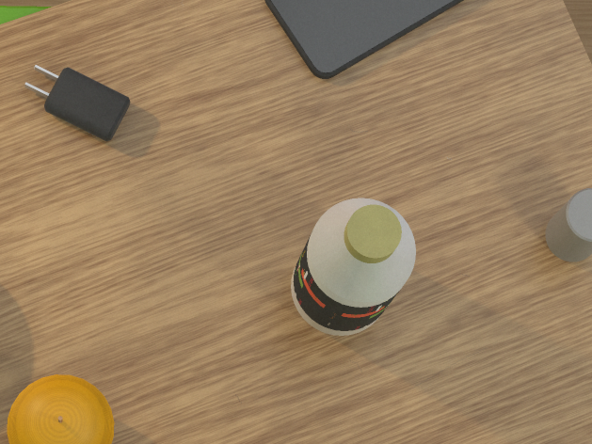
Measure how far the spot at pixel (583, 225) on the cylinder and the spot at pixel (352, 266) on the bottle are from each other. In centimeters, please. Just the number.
16.7

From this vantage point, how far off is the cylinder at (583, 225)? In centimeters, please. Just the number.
116.8

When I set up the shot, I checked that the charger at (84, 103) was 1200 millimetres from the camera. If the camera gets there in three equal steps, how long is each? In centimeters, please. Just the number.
40

